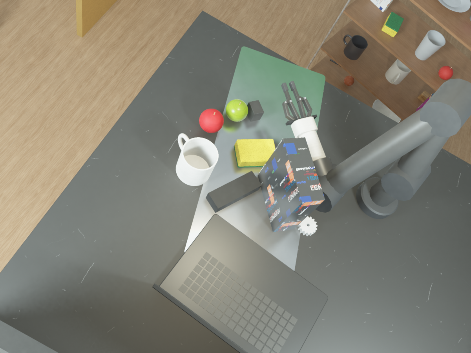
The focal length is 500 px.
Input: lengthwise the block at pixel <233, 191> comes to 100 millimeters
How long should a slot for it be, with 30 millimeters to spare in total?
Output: That would be 130 millimeters.
